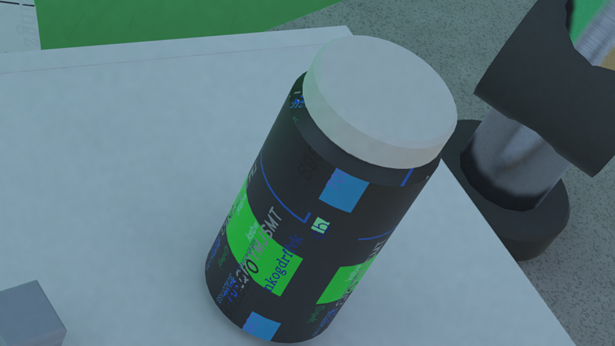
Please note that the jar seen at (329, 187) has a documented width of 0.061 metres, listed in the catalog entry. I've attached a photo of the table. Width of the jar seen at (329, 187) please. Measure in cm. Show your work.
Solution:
Actual span ~ 6.1 cm, as given
There's nothing to calculate: the width is 6.1 cm.
